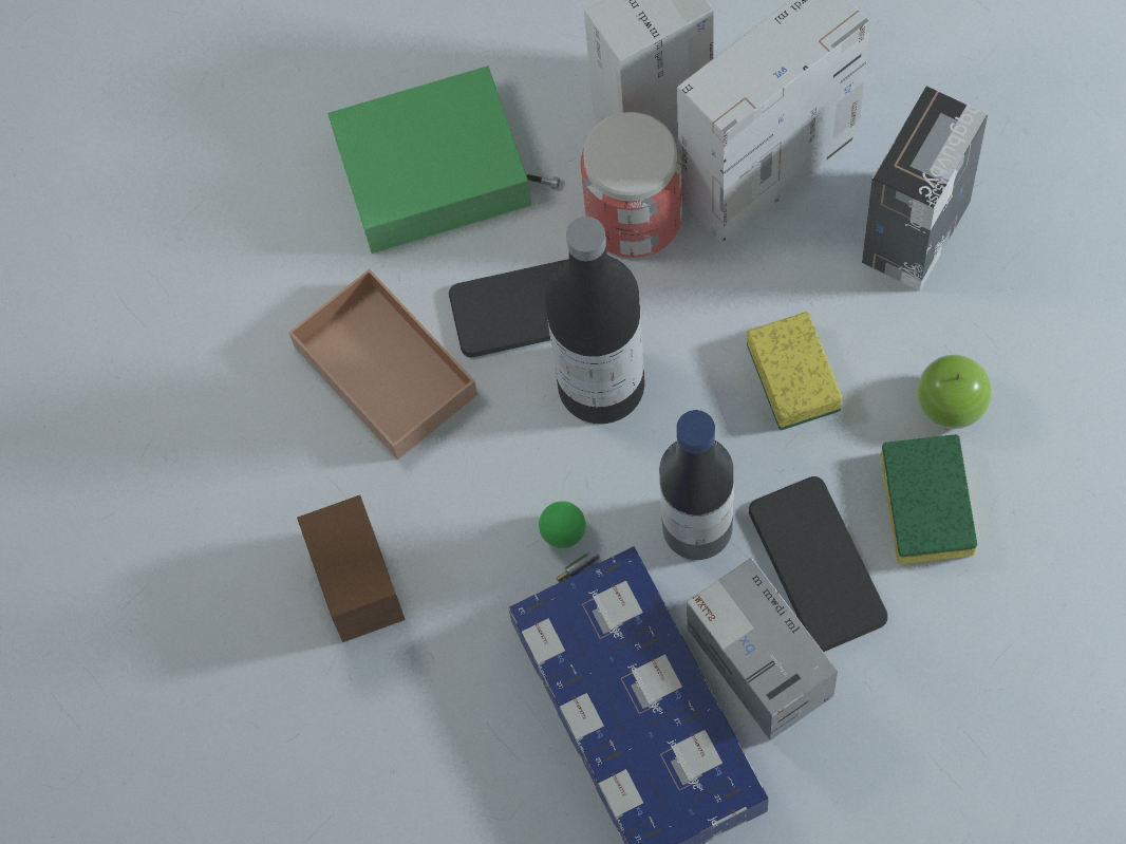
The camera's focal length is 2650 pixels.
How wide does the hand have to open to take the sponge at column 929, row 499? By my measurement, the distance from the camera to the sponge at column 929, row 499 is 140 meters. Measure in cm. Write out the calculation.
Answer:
140 meters can't be right, so I'll go by the picture.
Distance ≈ 224.0 cm
Edges: (888, 505), (967, 493)
Apparent size = √((967 − 888)² + (505 − 493)²) = 80 px
Real size = distance × apparent size ÷ focal length = 224.0 × 80 ÷ 2650 = 6.8 cm
